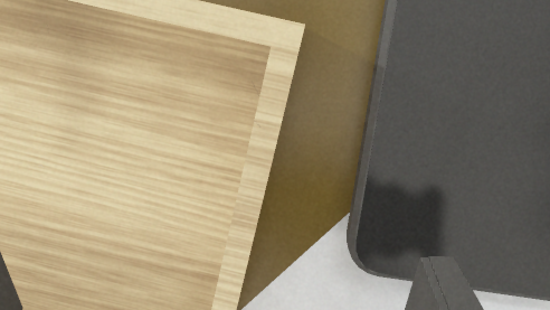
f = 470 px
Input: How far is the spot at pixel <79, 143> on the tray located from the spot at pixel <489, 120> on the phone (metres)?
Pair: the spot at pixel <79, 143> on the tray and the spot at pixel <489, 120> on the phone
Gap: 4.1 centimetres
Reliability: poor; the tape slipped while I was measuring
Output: Approx. 0.114 m
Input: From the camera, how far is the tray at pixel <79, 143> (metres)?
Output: Approx. 0.138 m
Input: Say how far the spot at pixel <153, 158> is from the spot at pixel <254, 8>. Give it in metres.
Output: Approx. 0.052 m
